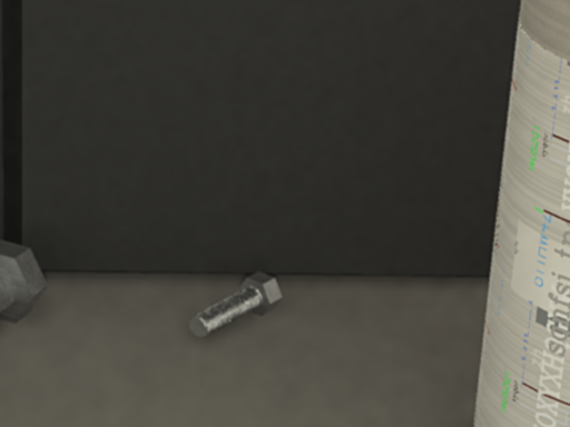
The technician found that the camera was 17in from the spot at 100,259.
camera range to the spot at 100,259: 17in
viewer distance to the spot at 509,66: 16.6in
